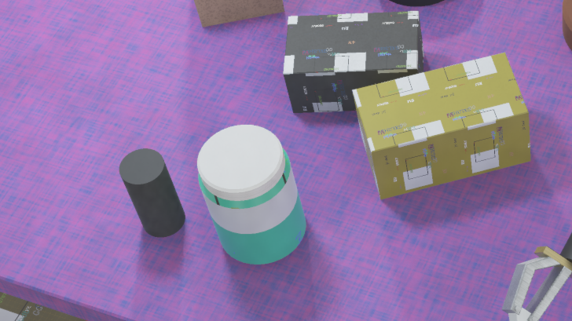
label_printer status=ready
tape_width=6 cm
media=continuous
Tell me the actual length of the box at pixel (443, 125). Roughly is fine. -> approximately 14 cm
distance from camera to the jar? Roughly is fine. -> approximately 115 cm
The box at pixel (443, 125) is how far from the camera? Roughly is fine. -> approximately 122 cm
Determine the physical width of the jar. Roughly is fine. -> approximately 7 cm
